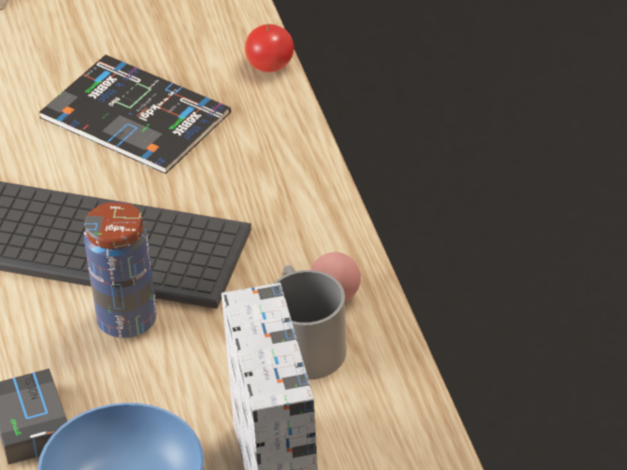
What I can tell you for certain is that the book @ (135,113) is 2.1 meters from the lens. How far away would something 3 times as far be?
6.3 meters.
